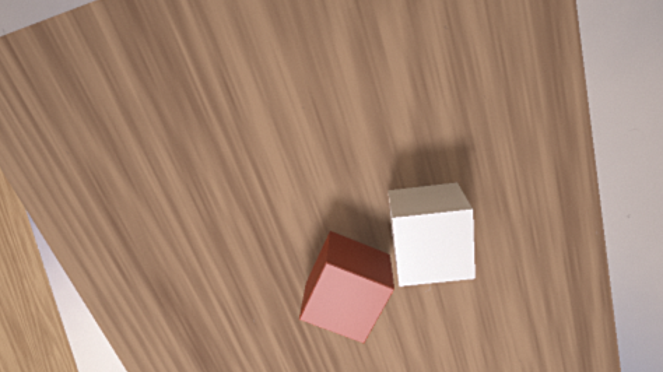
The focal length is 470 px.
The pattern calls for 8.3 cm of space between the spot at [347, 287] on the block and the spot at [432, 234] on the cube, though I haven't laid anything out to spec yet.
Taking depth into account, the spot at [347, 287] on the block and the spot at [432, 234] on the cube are 5.8 cm apart.
